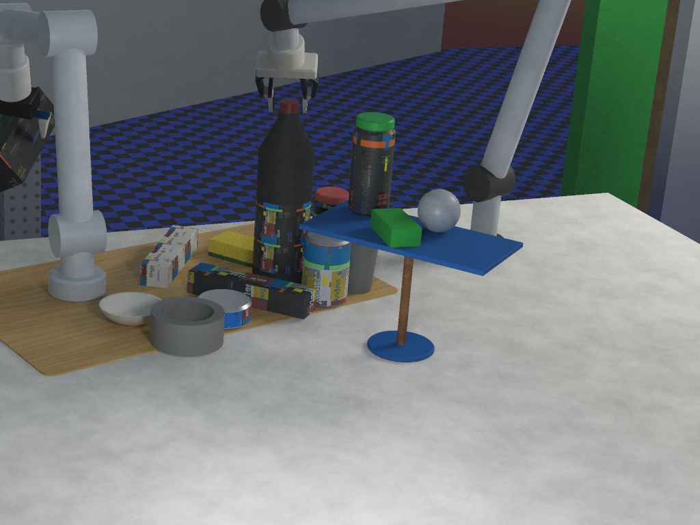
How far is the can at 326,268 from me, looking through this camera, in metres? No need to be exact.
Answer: 2.3
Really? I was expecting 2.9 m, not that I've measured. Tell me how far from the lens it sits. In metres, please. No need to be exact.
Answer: 2.3
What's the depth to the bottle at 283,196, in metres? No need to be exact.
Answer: 2.2
